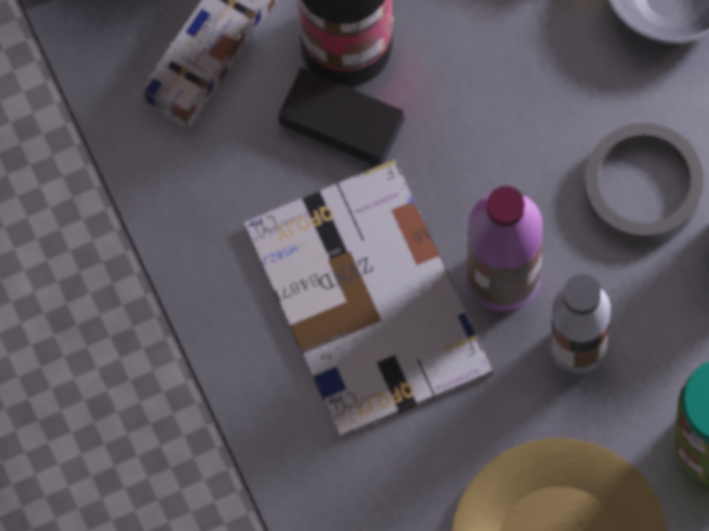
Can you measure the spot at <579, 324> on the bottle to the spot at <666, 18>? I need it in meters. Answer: 0.33 m.
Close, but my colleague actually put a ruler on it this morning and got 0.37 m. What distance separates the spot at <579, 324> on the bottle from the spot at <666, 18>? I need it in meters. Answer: 0.37 m.
